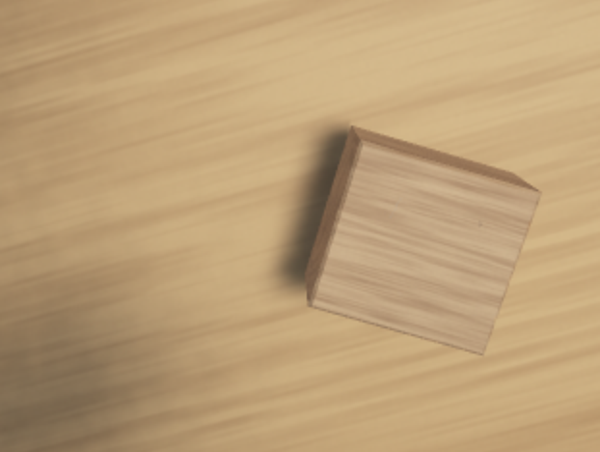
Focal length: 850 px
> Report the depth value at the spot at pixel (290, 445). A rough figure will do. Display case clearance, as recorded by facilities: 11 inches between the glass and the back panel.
9 inches
